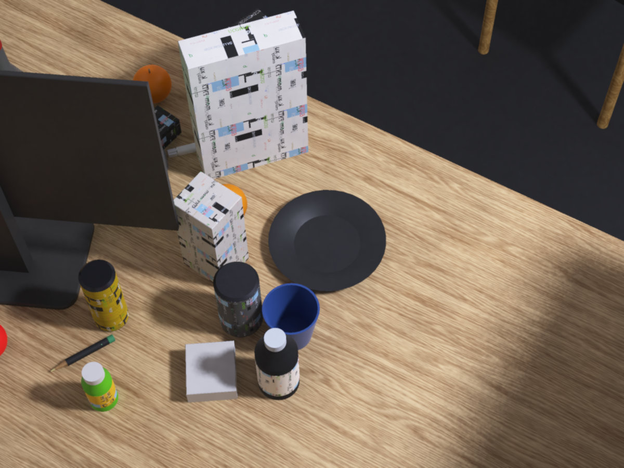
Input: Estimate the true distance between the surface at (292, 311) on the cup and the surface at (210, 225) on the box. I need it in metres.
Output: 0.2 meters.
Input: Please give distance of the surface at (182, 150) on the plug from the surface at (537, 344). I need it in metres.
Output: 0.7 meters.
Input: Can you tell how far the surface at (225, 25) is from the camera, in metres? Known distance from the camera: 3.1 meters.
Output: 3.1 meters.
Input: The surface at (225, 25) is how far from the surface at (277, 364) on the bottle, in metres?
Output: 1.7 meters.
